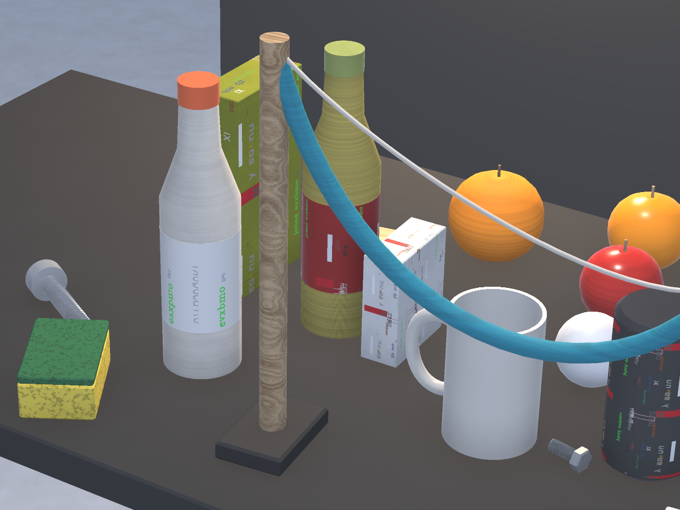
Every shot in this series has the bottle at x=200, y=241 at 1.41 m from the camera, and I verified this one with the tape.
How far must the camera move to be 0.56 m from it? 0.85 m
